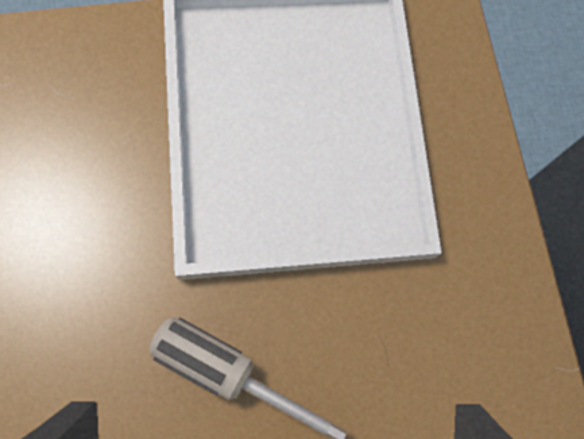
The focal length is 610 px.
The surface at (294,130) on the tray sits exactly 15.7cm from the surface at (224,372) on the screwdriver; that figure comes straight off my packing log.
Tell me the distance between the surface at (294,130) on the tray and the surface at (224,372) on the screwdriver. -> 15.7cm
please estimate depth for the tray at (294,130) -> 39.1cm
